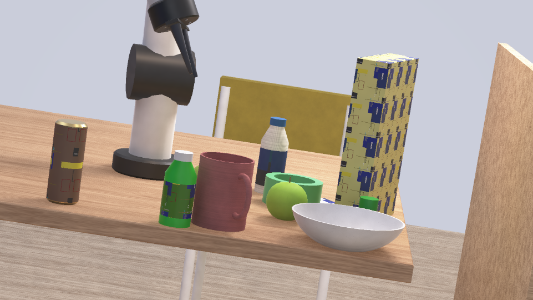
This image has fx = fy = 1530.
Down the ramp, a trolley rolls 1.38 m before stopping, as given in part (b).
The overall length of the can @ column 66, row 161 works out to 0.14 m.
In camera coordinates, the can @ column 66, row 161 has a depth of 2.47 m.
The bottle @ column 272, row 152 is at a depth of 2.83 m.
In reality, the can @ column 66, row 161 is 0.05 m wide.
